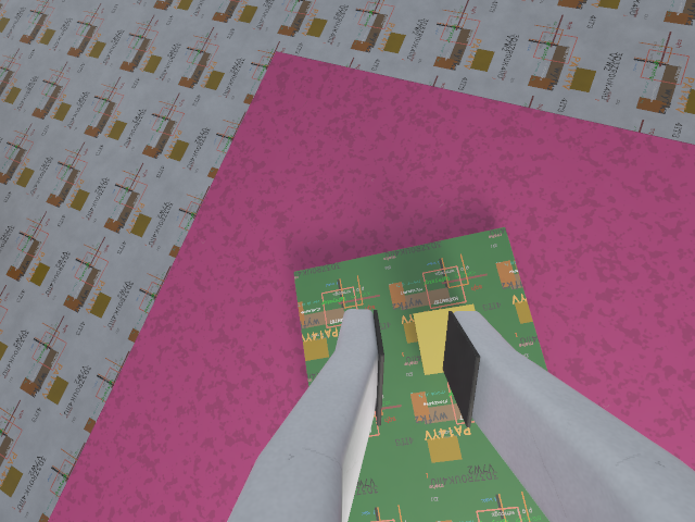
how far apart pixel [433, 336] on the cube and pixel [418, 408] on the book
5.6 cm
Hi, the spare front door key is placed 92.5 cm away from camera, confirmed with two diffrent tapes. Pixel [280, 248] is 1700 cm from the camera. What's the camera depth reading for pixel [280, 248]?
Roughly 28.1 cm. The 1700 cm figure must have the wrong number or unit.
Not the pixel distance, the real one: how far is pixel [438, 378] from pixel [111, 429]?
25.1 cm
